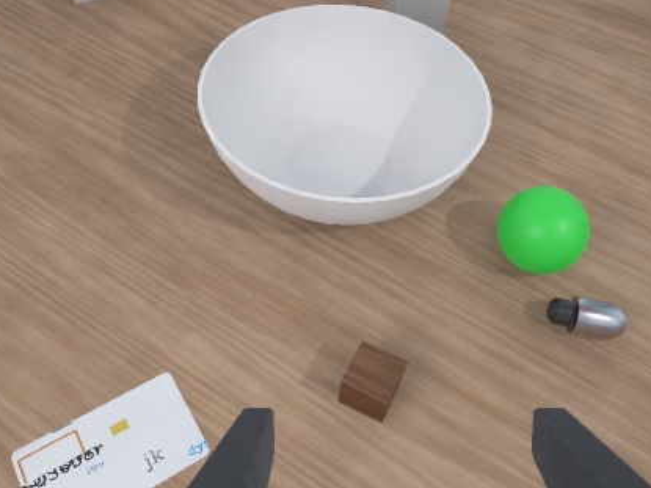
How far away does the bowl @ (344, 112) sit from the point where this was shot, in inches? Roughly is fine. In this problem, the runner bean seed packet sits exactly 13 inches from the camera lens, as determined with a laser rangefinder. 19 inches
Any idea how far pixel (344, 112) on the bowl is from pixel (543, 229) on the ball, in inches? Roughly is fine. 7 inches
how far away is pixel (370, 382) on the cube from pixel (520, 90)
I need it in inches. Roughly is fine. 12 inches
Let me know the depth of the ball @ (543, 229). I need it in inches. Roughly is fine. 14 inches
